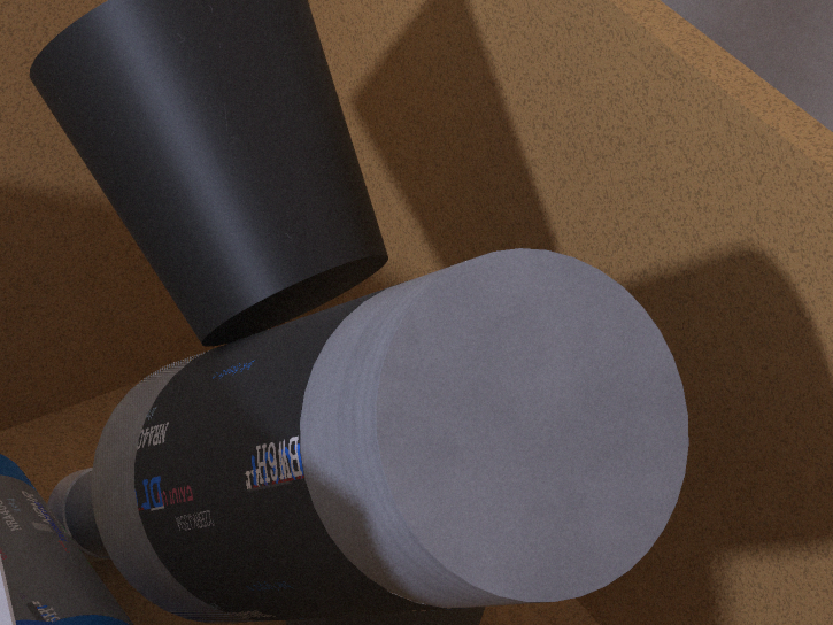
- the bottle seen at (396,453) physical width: 74 mm
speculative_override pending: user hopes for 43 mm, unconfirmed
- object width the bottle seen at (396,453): 74 mm
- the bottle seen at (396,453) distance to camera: 506 mm
